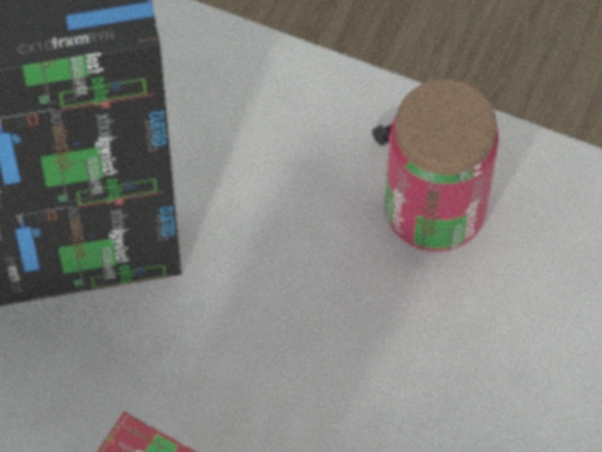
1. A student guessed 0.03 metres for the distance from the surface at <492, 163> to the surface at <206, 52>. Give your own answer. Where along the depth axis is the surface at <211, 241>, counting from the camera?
1.62 metres, roughly.
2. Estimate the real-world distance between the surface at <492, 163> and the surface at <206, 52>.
Looks like 0.27 metres.
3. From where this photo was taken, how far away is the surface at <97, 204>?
1.49 metres or so.
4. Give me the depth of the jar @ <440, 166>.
Approximately 1.51 metres.
